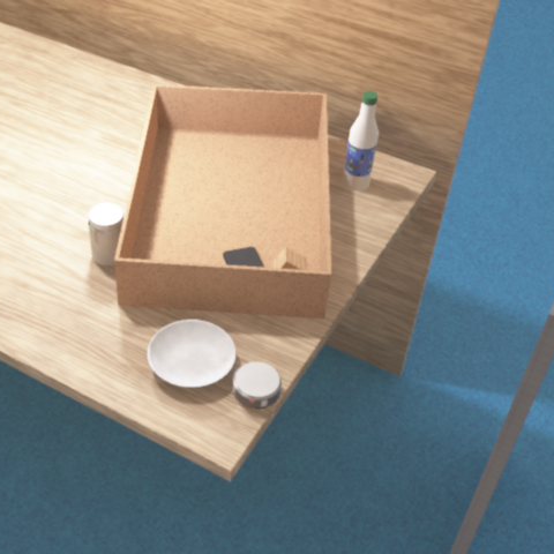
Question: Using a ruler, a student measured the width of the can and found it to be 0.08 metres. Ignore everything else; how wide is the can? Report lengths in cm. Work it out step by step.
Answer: Real size = 8.0 cm (from the question)
So the width is 8.0 cm.
